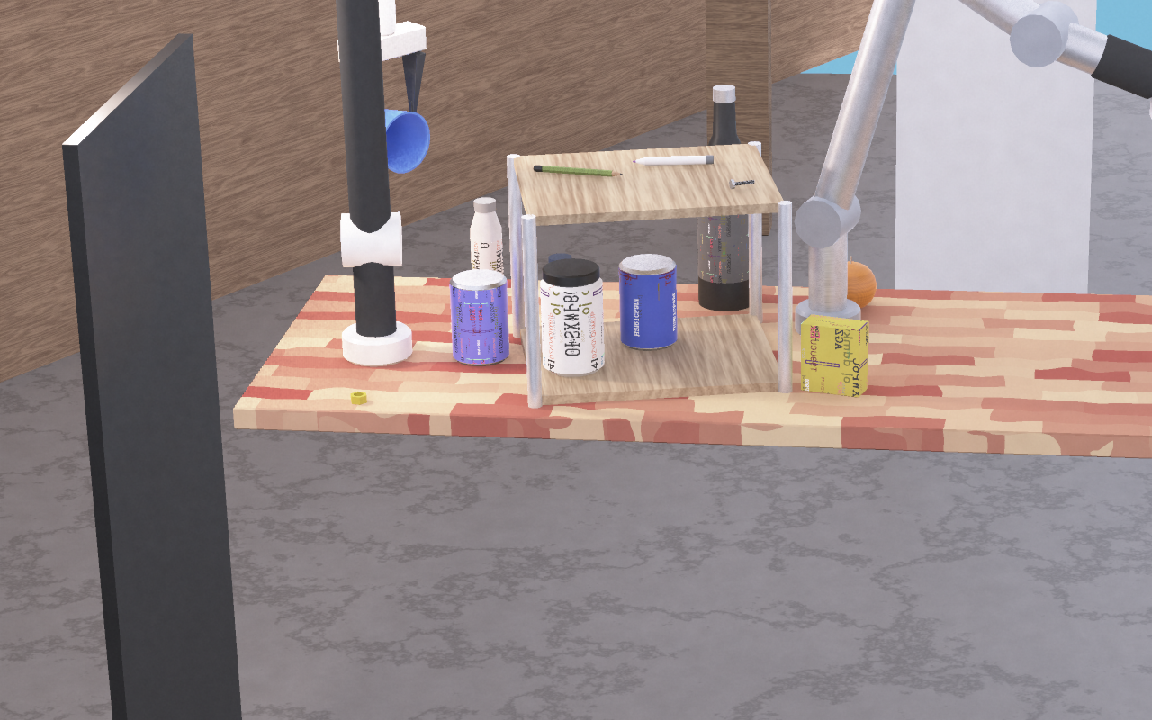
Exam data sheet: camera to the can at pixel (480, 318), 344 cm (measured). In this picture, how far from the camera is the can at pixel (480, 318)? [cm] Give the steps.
Distance = 344.0 cm (given)
Answer: 344.0 cm
